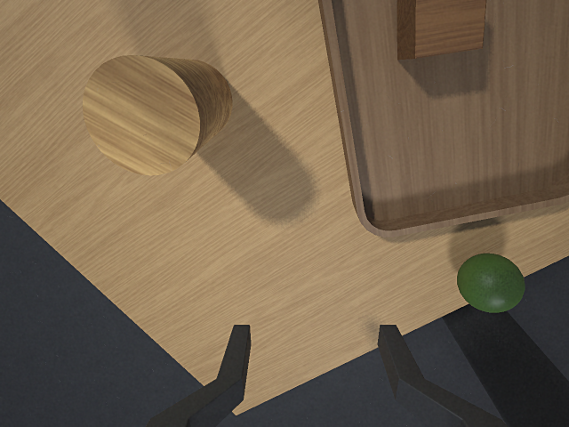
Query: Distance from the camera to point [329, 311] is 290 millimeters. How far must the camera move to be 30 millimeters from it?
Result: That comes to 260 millimeters.
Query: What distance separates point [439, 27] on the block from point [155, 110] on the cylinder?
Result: It comes to 145 millimeters.
